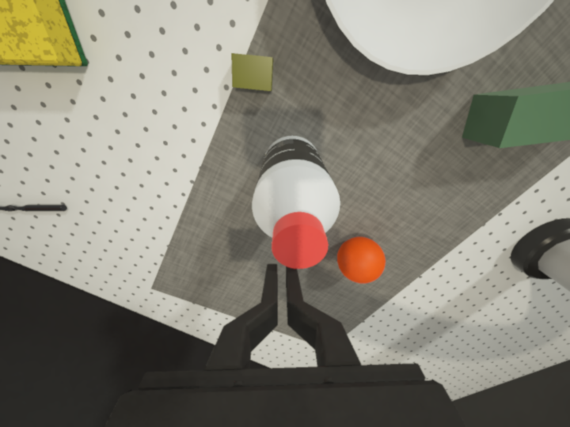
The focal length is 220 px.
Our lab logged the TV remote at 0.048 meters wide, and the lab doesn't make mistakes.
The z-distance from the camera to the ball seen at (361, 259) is 0.245 meters.
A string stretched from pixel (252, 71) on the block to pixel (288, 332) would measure 0.401 meters.
